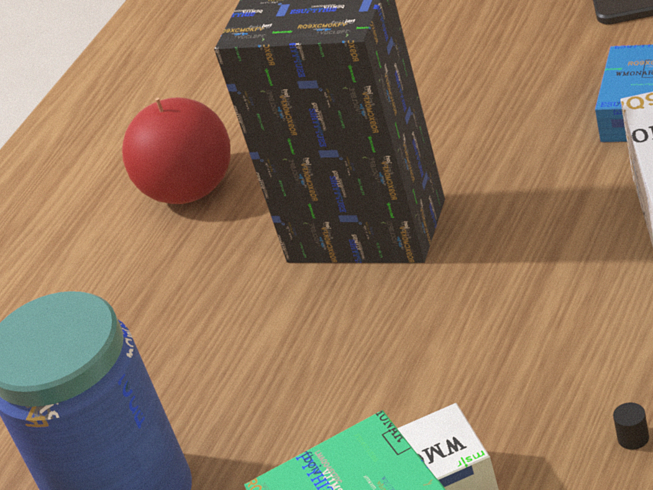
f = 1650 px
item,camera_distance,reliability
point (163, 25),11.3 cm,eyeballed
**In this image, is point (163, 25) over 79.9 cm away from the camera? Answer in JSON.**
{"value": true}

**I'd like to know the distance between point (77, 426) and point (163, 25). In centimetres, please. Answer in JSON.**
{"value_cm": 56.1}

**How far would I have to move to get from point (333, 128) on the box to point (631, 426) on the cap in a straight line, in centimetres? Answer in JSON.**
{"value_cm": 25.3}

